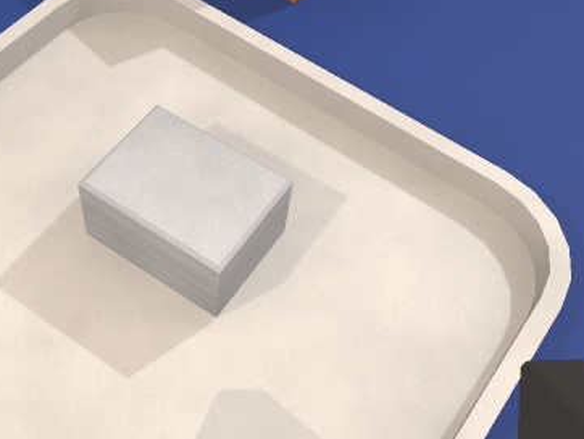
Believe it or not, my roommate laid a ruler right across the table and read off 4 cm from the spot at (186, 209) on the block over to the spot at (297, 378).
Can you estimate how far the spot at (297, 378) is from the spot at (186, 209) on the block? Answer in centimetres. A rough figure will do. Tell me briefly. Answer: From the spot at (186, 209) on the block to the spot at (297, 378) it is 4 cm.
